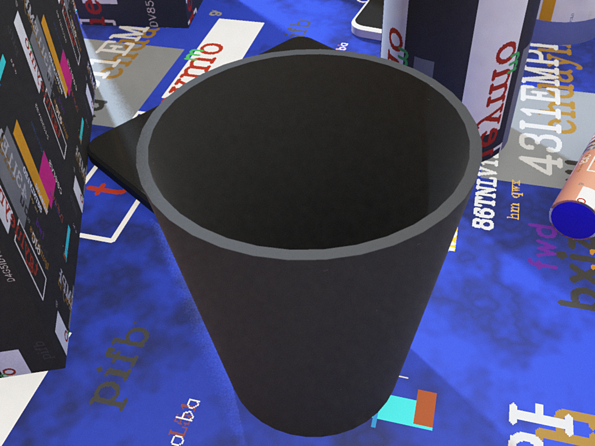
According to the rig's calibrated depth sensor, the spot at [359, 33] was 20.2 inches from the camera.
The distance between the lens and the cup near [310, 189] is 11.3 inches.
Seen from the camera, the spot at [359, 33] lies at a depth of 20.2 inches.
